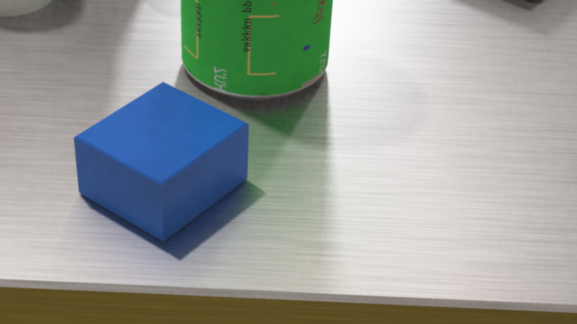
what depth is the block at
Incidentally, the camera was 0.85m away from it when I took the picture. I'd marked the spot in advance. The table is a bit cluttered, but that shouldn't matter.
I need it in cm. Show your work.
Distance = 85.0 cm, as given
No estimate is needed, so the answer is 85.0 cm.
